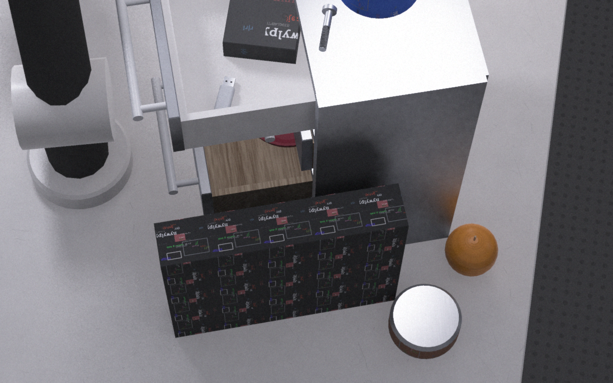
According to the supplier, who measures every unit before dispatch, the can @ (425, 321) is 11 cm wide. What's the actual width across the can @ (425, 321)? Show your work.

Physical span ~ 11.0 cm, as given
Answer: 11.0 cm
